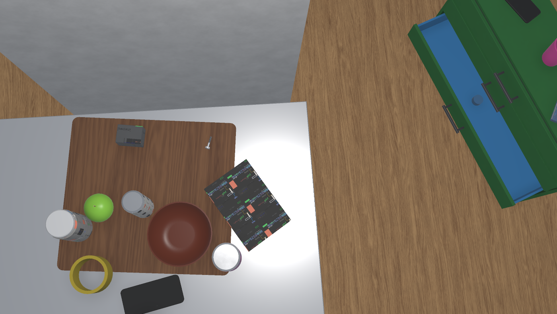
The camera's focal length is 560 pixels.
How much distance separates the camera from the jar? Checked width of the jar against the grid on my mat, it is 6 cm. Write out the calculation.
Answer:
Physical size = 6.0 cm (given)
Endpoints: (66, 239), (71, 211)
Size in the image = √((71 − 66)² + (239 − 211)²) = 28 px
Depth = focal length × physical size / size in the image = 560 × 6.0 / 28 = 120.0 cm
